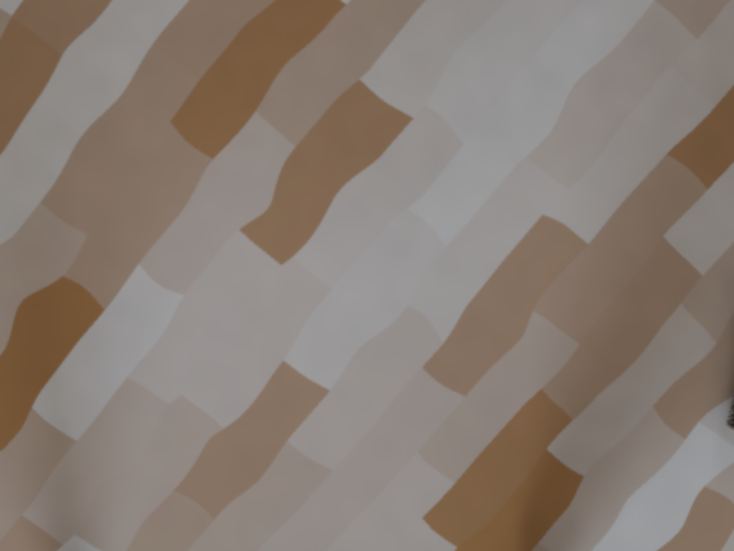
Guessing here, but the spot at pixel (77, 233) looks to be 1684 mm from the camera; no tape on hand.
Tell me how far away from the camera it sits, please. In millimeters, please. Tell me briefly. Relative to the camera, the spot at pixel (77, 233) sits at a depth of 117 mm.
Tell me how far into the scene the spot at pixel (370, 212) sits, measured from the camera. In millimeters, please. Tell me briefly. The range from the camera to the spot at pixel (370, 212) is 121 mm.
